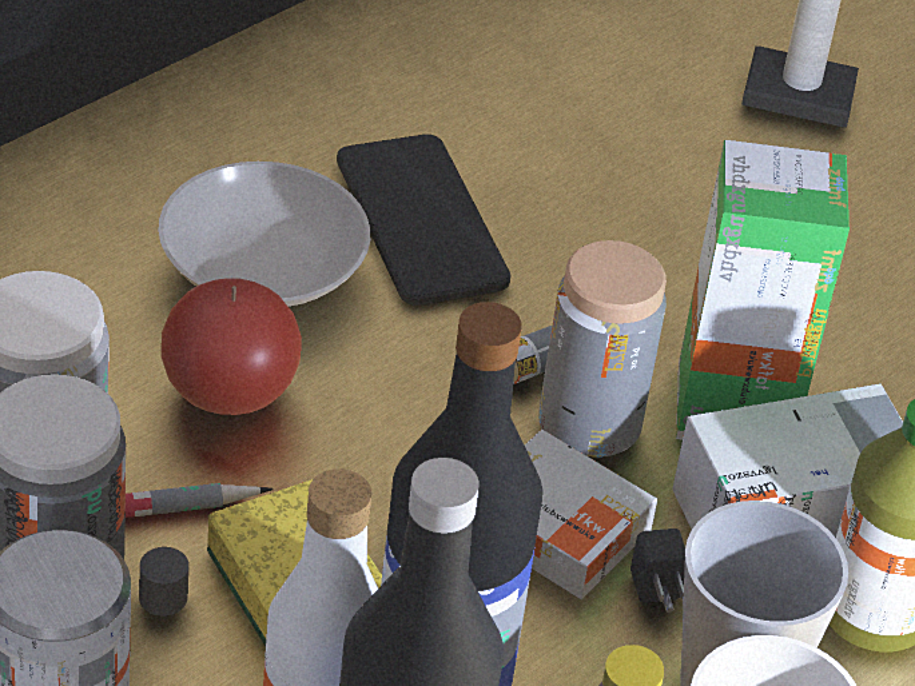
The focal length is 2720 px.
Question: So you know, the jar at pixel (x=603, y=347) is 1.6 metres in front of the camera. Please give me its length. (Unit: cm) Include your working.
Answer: Distance = 160.0 cm (as stated)
Endpoints: (581, 452), (622, 242)
Apparent size = √((622 - 581)² + (452 - 242)²) = 214 px
Physical size = distance · apparent size / focal length = 160.0 · 214 / 2720 = 12.6 cm
